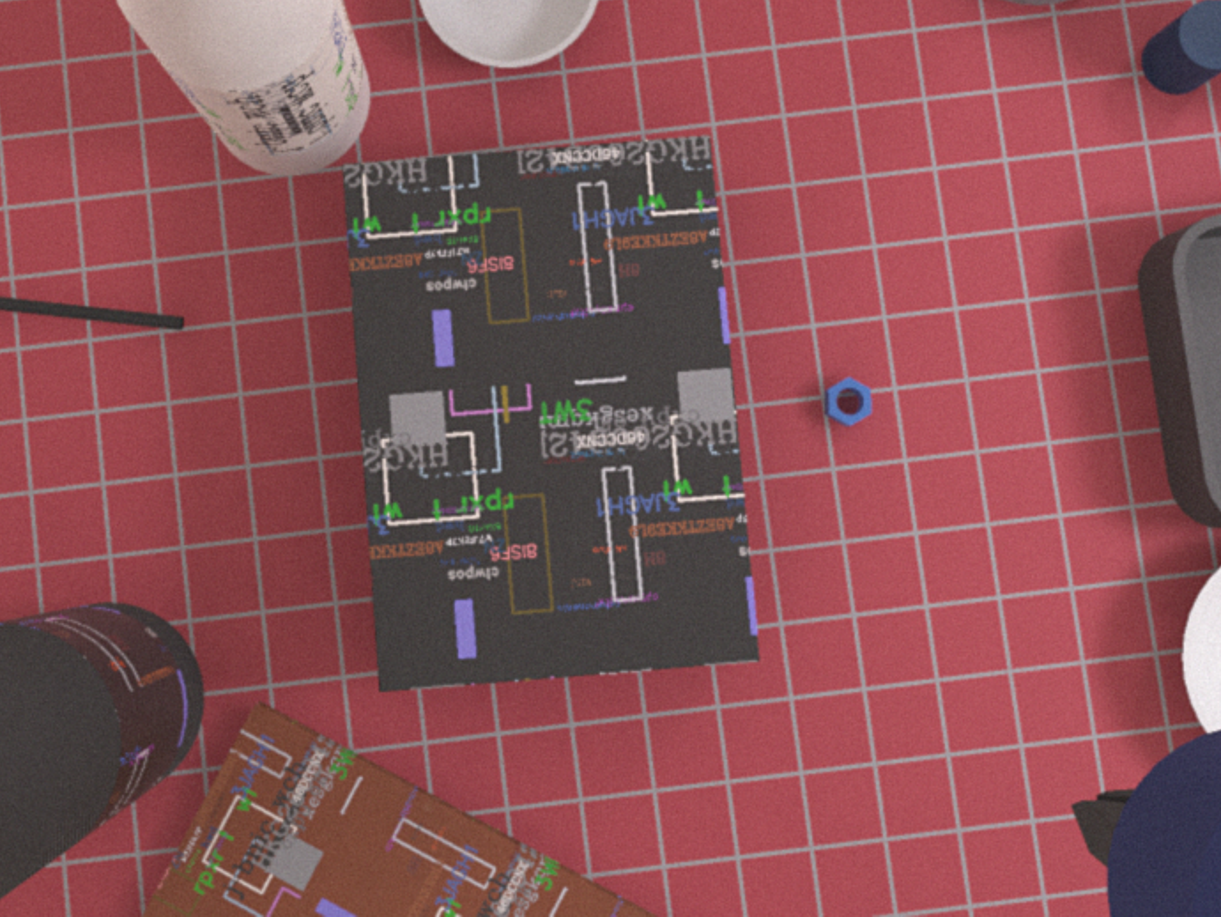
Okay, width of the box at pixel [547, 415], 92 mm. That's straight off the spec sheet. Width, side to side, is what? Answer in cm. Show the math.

Real size ≈ 9.2 cm (from the question)
No estimate is needed, so the answer is 9.2 cm.
